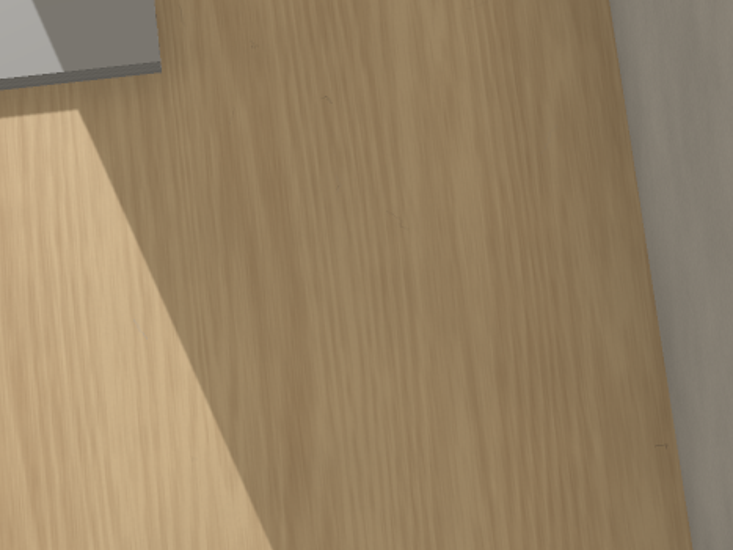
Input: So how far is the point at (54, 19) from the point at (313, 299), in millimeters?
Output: 91 millimeters.
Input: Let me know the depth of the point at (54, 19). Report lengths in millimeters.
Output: 671 millimeters.
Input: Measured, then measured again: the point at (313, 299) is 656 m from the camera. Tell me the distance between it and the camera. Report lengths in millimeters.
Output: That 656 m doesn't fit this picture. I'd estimate 656 millimeters.
